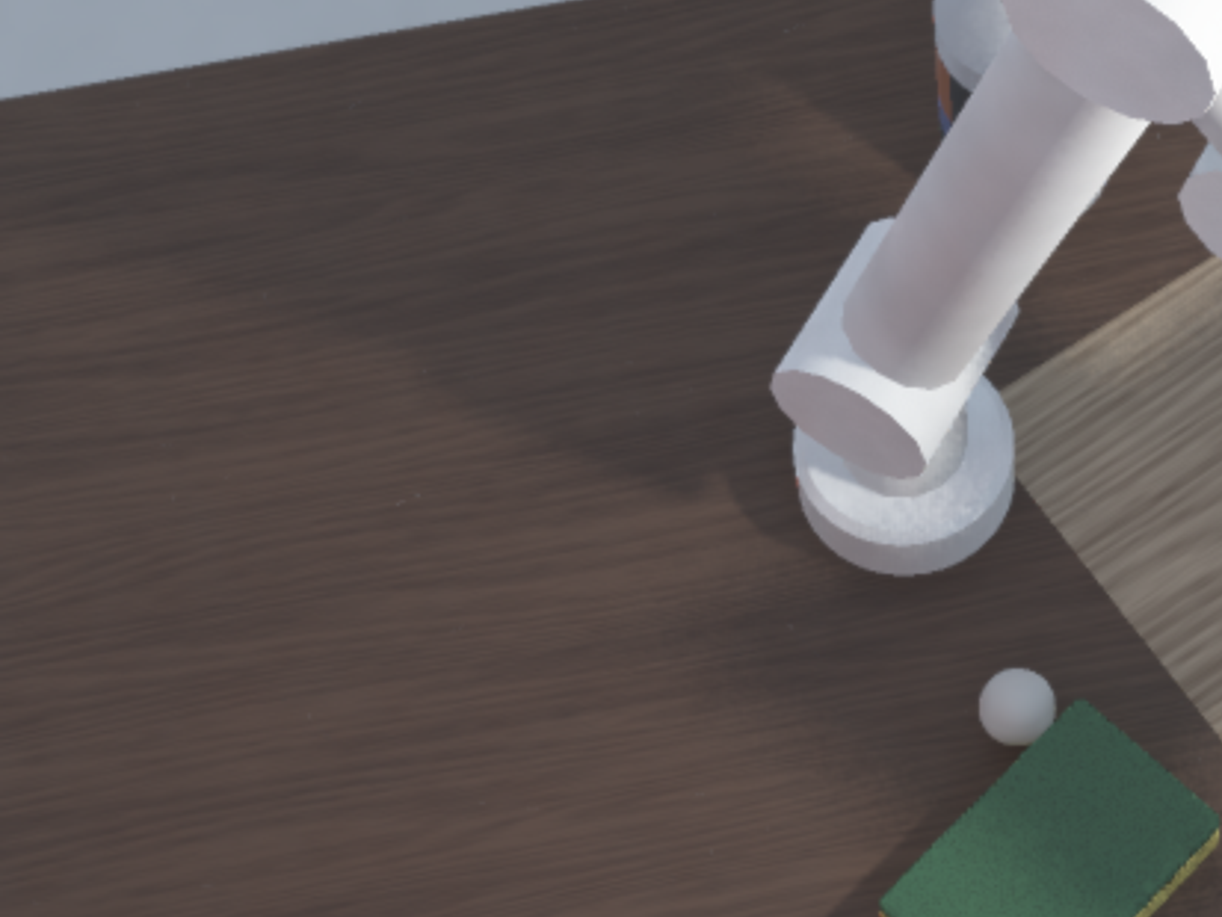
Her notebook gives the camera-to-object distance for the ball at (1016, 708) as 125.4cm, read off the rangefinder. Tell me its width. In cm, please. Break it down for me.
Distance ≈ 125.4 cm, as given
Endpoints: (980, 706), (1054, 706)
Size in pixels = 1054 - 980 = 74 px
Focal length ≈ 3420 px
Real size = distance × size in pixels / focal length = 125.4 × 74 / 3420 = 2.7 cm
